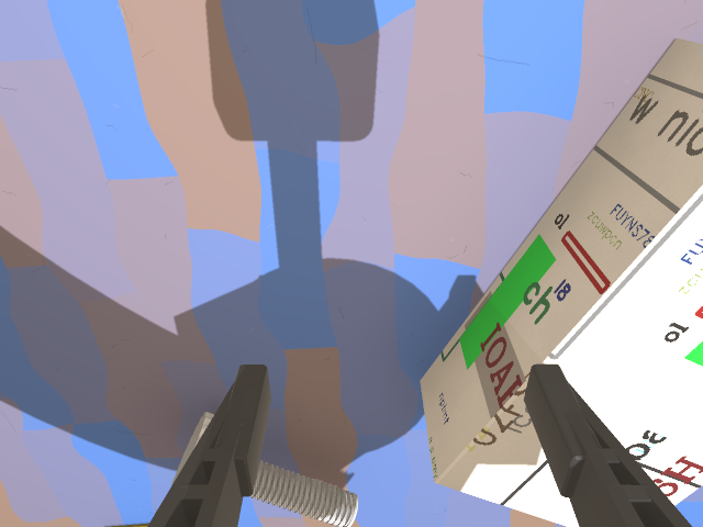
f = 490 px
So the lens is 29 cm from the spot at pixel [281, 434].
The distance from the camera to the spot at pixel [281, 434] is 29 cm.
